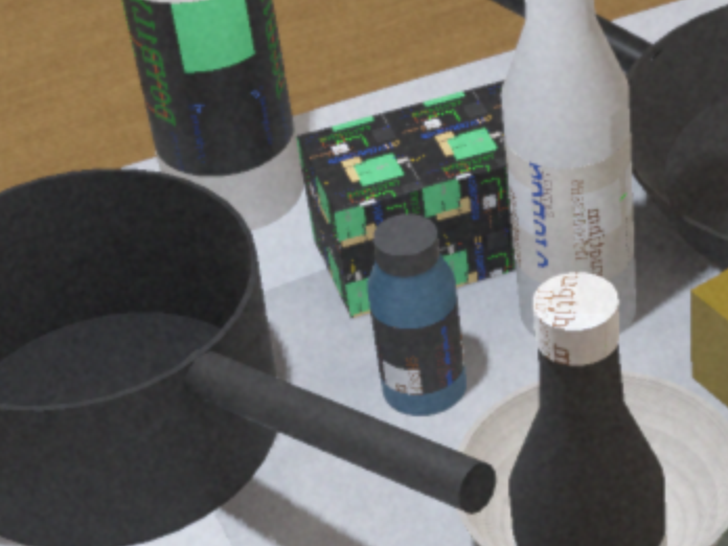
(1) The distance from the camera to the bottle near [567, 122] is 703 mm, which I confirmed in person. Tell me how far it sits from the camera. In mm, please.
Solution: 703mm
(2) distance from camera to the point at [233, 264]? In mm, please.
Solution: 761mm
